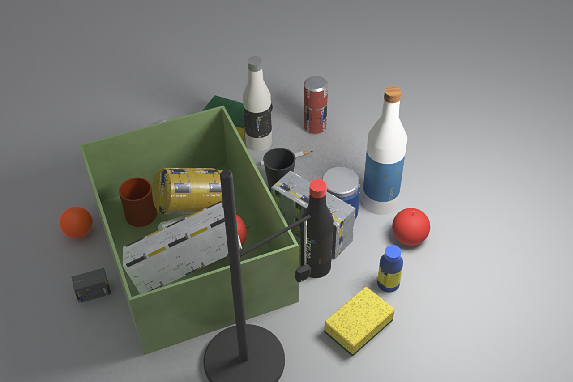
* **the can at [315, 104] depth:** 1.71 meters
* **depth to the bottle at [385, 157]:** 1.49 meters
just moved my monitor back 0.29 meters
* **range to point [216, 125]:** 1.62 meters
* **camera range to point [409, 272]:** 1.51 meters
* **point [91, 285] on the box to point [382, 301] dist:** 0.54 meters
